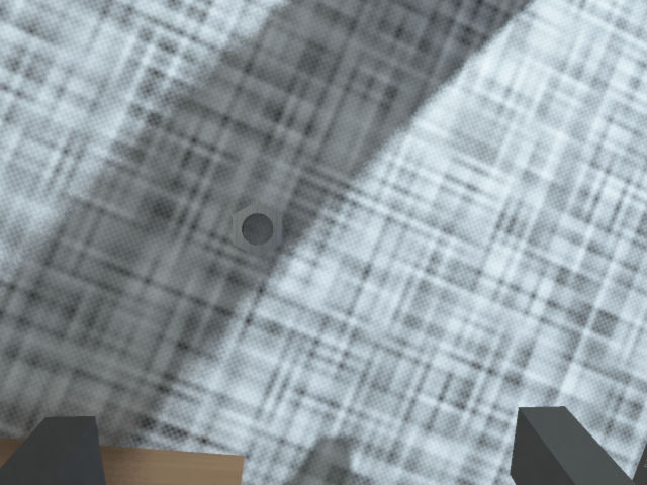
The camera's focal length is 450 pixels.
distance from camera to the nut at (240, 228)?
I'd say 6.8 inches.
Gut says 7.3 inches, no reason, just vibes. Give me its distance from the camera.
About 6.8 inches from the camera.
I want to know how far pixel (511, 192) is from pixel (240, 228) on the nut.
approx 4.7 inches
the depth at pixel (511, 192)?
Around 7.7 inches.
